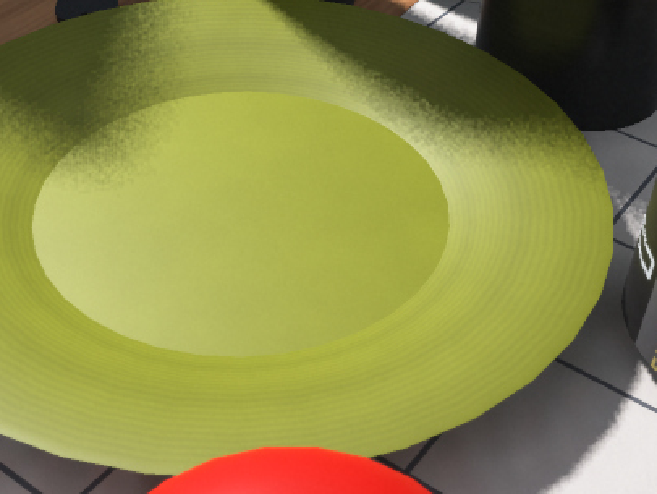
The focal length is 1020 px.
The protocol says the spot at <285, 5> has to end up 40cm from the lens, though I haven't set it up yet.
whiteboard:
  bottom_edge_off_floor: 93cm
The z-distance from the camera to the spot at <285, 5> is 37.6cm.
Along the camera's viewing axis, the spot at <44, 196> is 30.7cm out.
